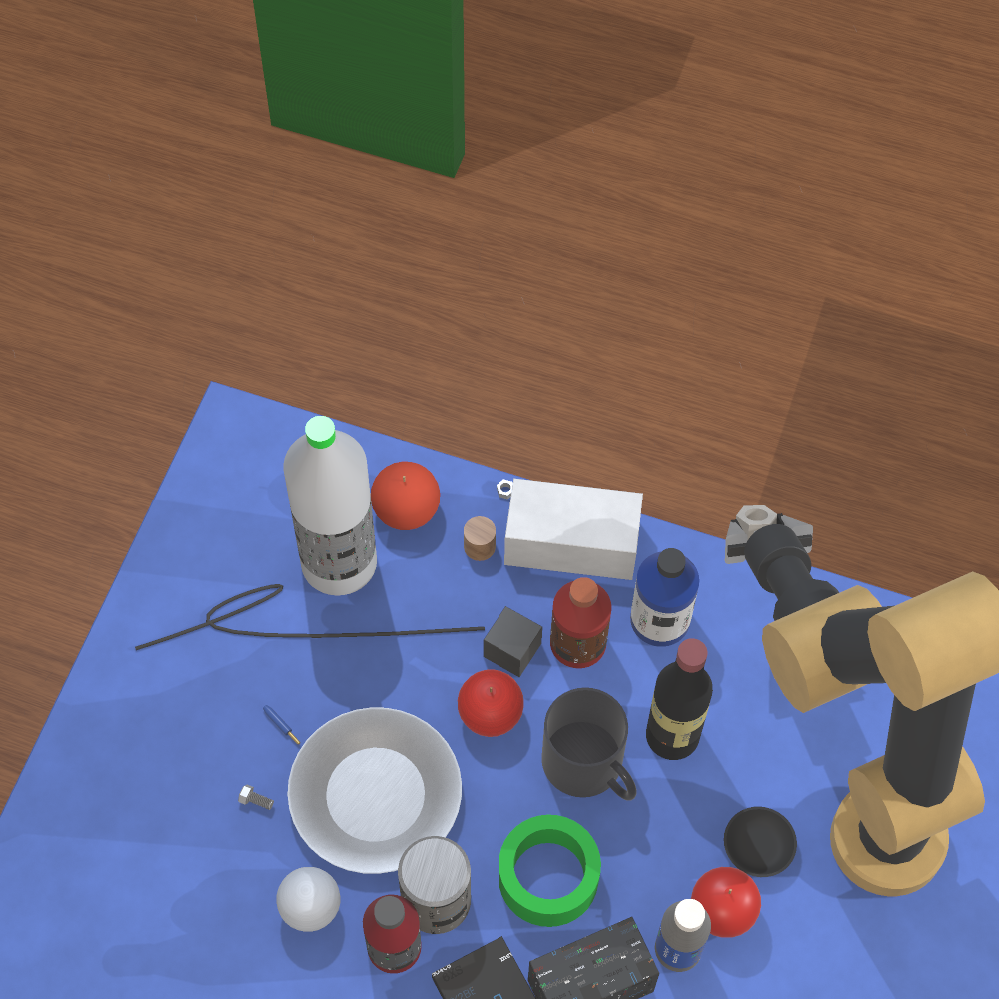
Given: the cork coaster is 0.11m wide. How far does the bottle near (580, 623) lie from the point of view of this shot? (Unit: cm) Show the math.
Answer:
Actual size ≈ 6.3 cm
Opposite edges: (551, 620), (609, 625)
Apparent size = √((609 − 551)² + (625 − 620)²) = 58 px
Focal length ≈ 2000 px
Depth = focal length × actual size ÷ apparent size = 2000 × 6.3 ÷ 58 = 217.2 cm
